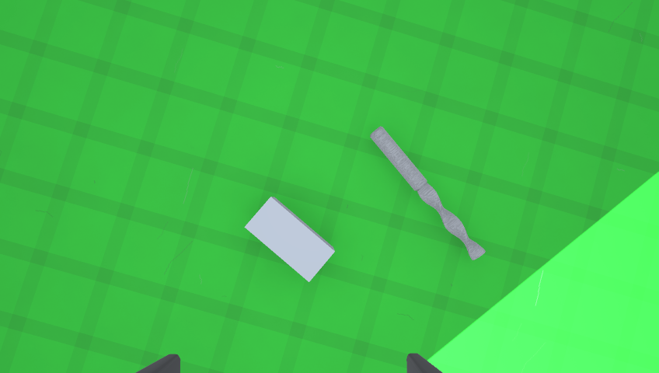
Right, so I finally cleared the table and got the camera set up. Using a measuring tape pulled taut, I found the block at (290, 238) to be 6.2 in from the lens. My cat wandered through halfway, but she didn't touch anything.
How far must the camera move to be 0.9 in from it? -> 5.3 in
